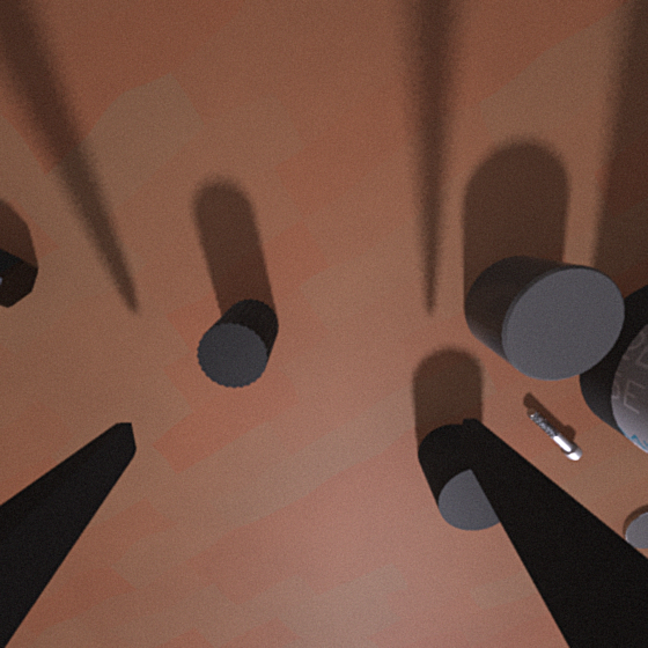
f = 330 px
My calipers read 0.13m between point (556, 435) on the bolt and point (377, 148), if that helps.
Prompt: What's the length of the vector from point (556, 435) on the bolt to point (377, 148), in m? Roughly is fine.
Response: 0.13m

